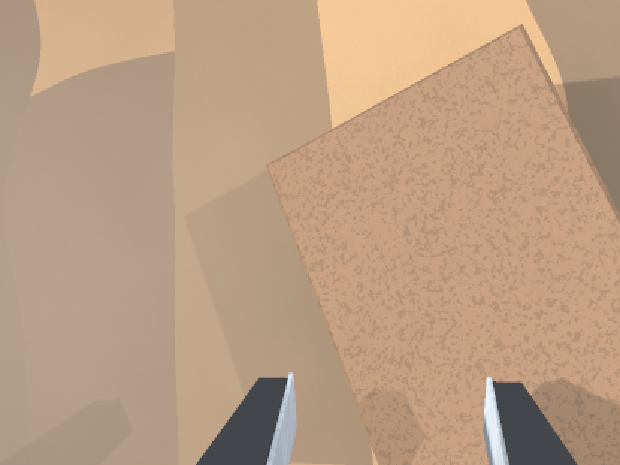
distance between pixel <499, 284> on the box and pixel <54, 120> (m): 0.153
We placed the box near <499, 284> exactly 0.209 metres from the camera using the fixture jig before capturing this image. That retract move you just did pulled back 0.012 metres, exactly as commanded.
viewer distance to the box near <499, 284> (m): 0.209
